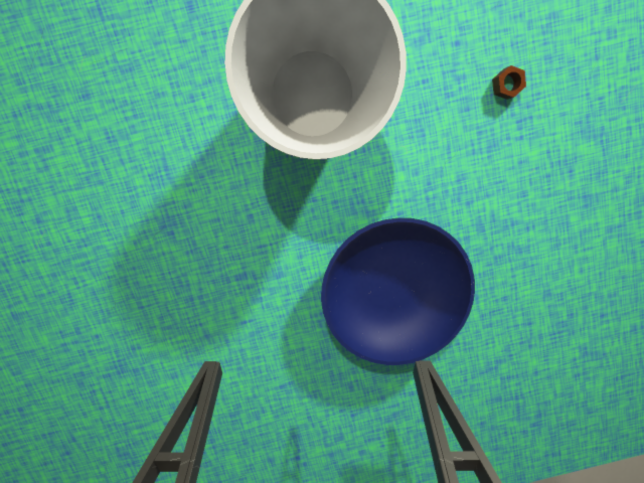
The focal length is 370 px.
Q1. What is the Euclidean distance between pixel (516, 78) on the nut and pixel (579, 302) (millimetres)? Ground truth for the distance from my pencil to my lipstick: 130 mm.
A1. Roughly 195 mm.

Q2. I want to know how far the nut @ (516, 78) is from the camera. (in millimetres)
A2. Roughly 272 mm.

